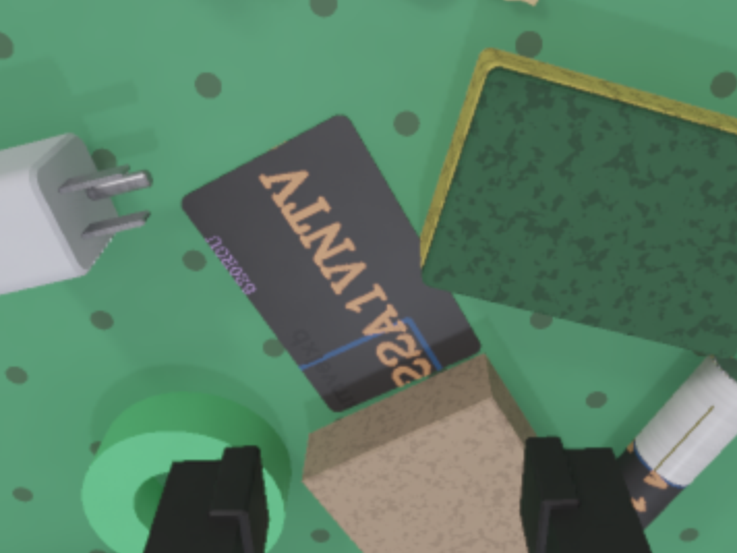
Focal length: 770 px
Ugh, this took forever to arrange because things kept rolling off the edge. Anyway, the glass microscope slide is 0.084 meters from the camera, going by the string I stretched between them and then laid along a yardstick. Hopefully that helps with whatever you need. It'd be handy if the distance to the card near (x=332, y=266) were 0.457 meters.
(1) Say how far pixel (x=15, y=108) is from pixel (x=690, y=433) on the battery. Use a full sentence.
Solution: A string stretched from pixel (x=690, y=433) on the battery to pixel (x=15, y=108) would measure 0.211 meters.
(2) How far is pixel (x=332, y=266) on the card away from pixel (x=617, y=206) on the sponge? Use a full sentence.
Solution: Measured point to point, pixel (x=332, y=266) on the card and pixel (x=617, y=206) on the sponge are 0.082 meters apart.
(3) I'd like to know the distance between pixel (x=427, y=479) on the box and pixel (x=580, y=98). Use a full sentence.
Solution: The straight-line distance between pixel (x=427, y=479) on the box and pixel (x=580, y=98) is 0.123 meters.
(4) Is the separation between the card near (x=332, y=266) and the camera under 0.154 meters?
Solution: No
